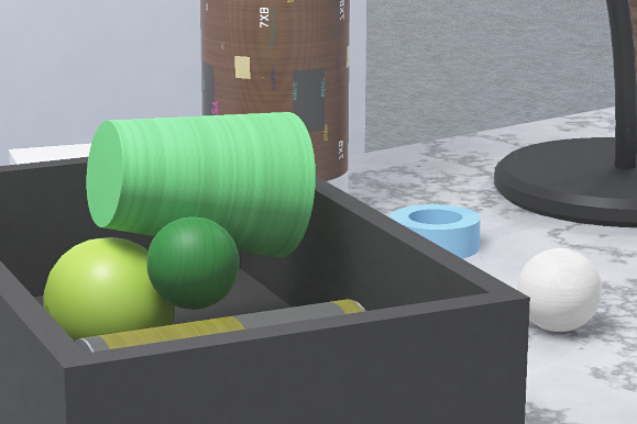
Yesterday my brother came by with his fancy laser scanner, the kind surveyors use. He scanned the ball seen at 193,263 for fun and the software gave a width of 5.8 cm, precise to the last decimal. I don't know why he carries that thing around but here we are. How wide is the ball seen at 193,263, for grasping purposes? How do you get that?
Physical span ≈ 5.8 cm (from the question)
There's nothing to calculate: the width is 5.8 cm.
